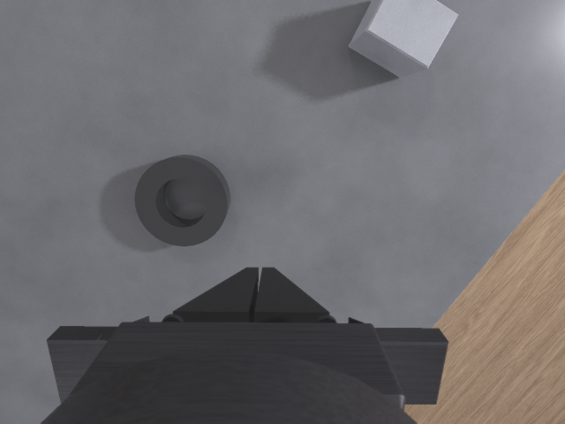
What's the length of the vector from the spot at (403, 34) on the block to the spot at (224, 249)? 0.173 m
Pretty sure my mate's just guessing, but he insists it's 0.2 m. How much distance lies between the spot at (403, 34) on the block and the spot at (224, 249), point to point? 0.173 m
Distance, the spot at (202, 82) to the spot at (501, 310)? 1.502 m
